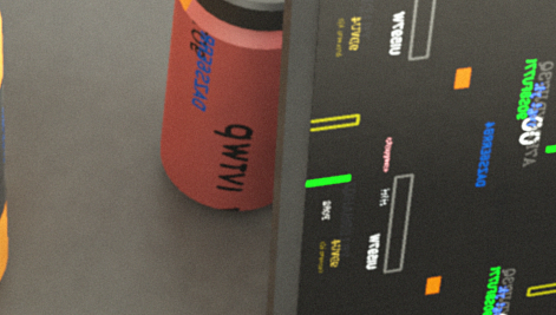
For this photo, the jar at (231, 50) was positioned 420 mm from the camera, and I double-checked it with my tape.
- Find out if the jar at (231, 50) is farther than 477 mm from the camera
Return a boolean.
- false
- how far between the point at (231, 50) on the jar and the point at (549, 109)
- around 84 mm
